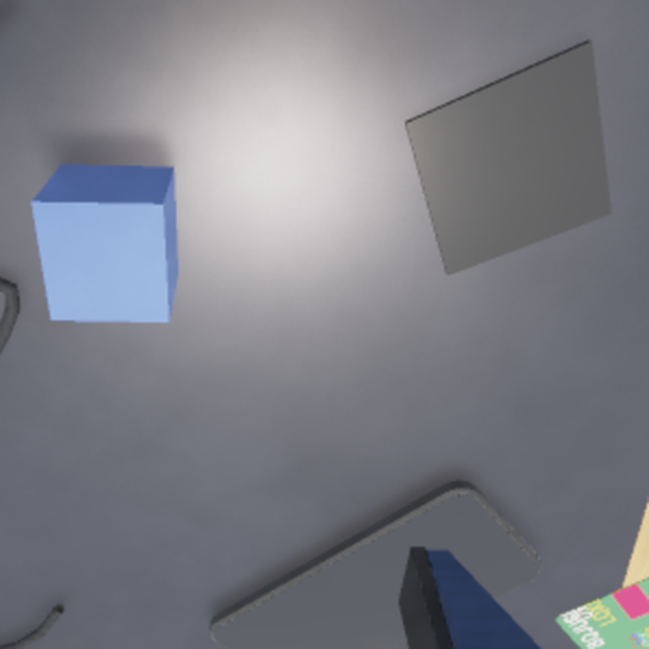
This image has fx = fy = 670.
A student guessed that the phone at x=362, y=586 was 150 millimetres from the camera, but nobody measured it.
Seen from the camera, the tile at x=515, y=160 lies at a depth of 228 millimetres.
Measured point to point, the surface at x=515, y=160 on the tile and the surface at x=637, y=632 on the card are 267 millimetres apart.
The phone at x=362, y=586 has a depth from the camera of 310 millimetres.
